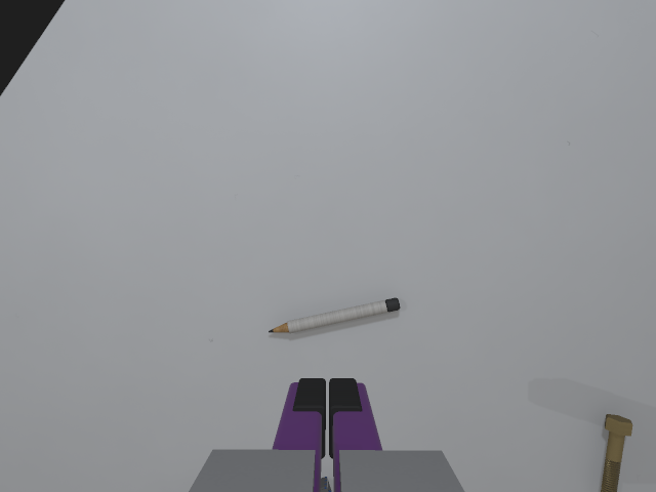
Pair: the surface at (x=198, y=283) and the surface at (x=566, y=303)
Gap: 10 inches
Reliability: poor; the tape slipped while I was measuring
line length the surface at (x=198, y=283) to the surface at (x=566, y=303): 10.6 inches
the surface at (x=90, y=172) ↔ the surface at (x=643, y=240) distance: 15.8 inches
